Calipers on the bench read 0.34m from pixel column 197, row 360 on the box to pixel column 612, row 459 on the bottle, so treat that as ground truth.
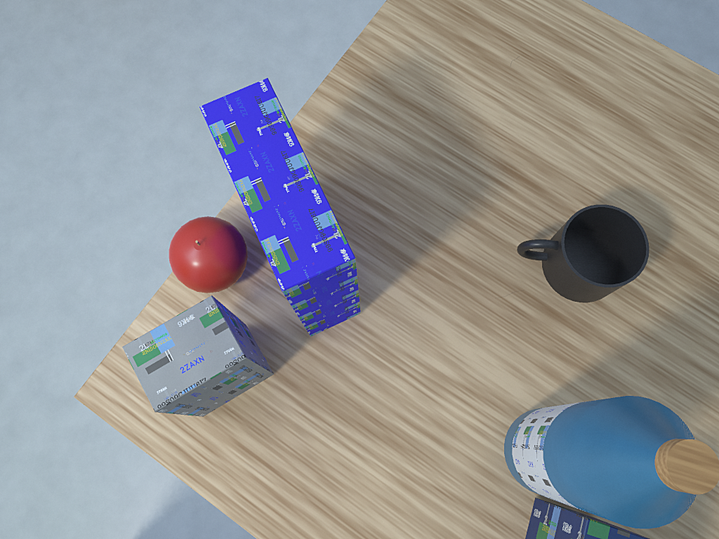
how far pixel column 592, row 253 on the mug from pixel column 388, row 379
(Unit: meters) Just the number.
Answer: 0.279
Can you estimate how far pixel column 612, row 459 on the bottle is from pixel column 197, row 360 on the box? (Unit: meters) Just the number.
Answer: 0.34
